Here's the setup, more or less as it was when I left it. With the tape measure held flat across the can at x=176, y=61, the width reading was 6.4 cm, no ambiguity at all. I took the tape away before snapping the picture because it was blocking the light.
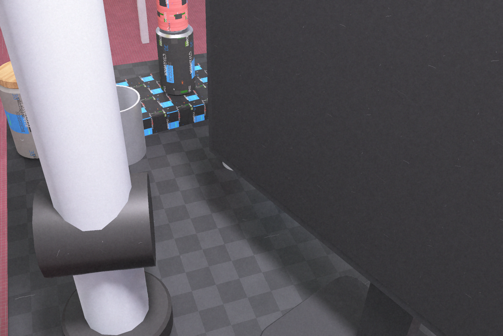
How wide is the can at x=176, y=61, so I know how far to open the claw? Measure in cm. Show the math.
True span ≈ 6.4 cm (as stated)
Answer: 6.4 cm
